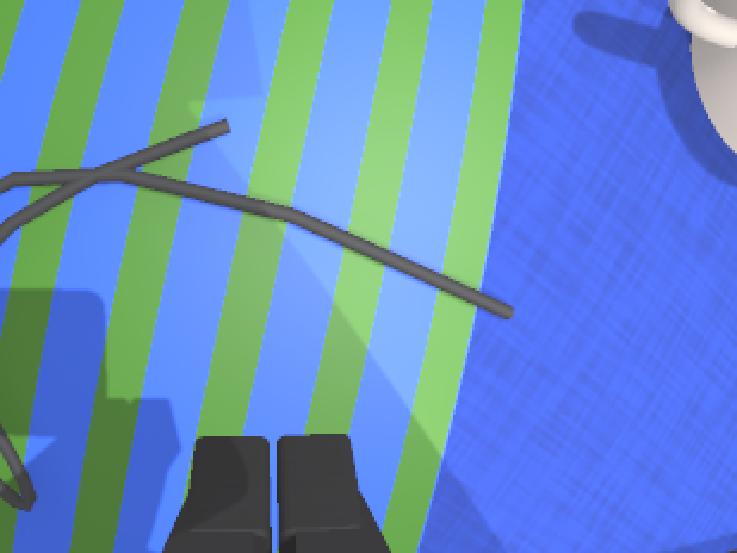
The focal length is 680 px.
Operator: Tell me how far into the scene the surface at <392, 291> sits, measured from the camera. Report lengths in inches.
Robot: 6.9 inches.
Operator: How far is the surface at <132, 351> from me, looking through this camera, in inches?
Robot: 6.3 inches.
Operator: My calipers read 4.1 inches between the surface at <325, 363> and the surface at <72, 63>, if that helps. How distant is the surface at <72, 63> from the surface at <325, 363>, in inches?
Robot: 4.1 inches.
